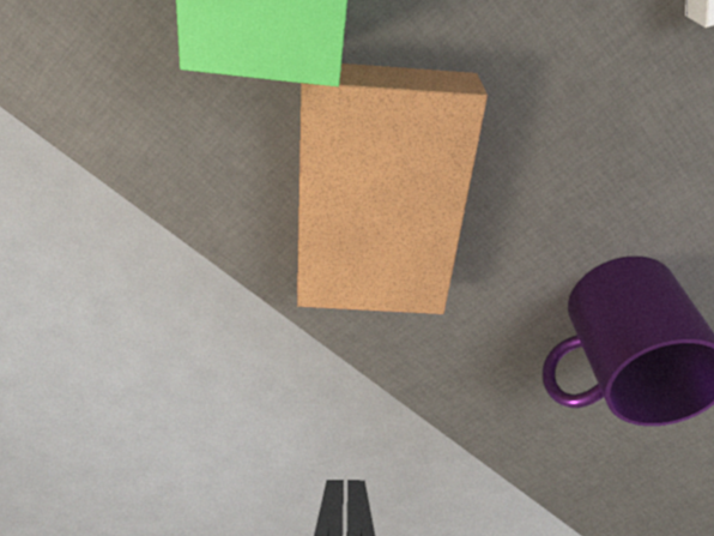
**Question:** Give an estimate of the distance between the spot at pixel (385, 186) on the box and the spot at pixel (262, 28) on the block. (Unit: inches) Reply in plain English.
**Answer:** Roughly 4.8 inches in a straight line.

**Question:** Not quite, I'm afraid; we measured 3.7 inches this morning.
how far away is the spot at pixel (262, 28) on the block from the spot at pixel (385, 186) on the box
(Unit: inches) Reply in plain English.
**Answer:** 3.7 inches

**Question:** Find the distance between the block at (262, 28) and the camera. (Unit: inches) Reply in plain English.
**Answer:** The camera is 8.6 inches from the block at (262, 28).

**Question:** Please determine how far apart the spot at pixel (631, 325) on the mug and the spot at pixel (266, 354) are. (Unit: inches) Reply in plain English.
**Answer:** Straight line: 33.6 inches.

